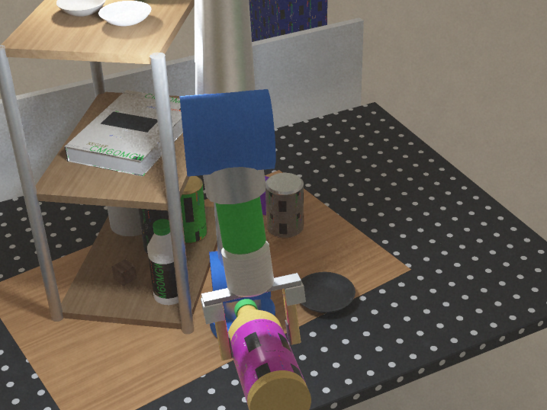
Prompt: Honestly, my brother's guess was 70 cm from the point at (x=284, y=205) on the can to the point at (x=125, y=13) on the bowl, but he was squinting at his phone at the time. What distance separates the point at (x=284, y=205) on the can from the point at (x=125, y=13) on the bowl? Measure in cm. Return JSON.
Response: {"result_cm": 51.1}

